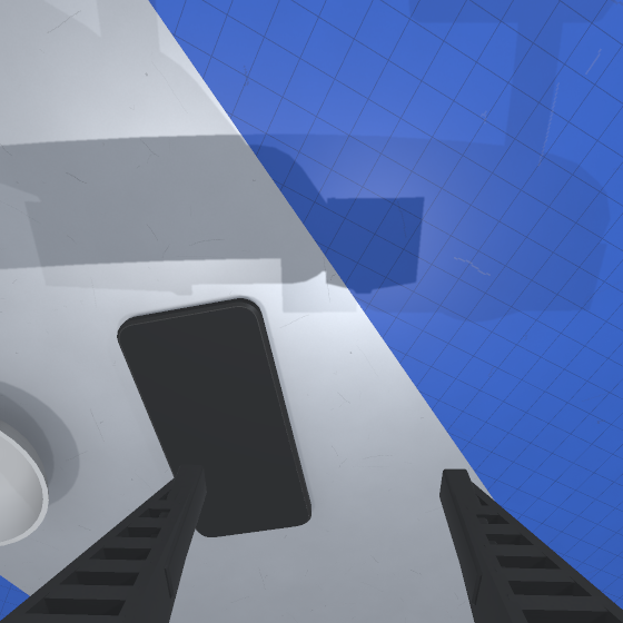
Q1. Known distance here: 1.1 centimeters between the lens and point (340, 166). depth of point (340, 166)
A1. 1.1 centimeters can't be right. It looks like about 20.2 centimeters.

